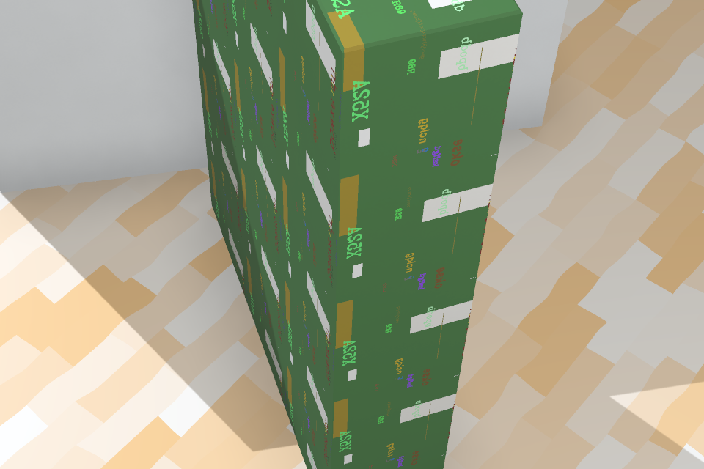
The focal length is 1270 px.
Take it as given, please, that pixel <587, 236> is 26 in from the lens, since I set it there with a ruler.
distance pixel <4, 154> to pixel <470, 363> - 10.2 in
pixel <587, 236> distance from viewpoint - 26 in
